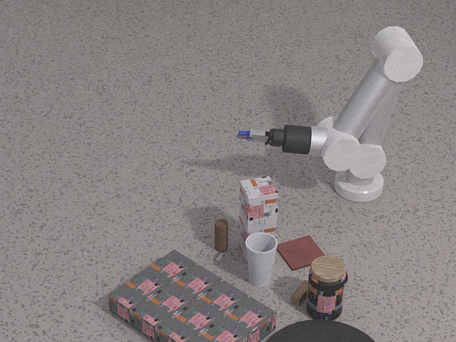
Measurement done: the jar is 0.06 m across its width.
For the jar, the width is 0.06 m.
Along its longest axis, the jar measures 0.11 m.
